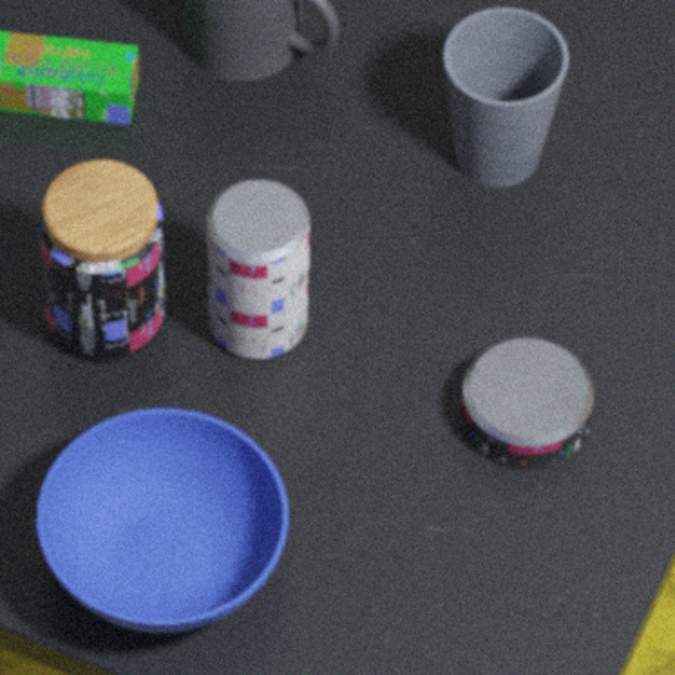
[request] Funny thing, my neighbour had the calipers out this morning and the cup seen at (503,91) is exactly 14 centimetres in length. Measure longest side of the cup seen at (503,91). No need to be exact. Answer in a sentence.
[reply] It's 14 centimetres long.
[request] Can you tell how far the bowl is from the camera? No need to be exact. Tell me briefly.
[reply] 288 centimetres from the camera.
